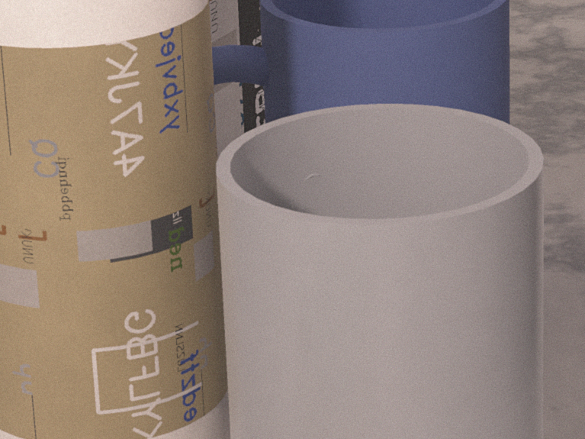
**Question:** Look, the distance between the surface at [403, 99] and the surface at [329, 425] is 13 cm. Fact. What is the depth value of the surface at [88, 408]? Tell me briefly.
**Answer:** Depth: 55.2 cm.

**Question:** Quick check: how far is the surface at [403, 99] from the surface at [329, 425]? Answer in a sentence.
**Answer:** You said it's 13 cm.

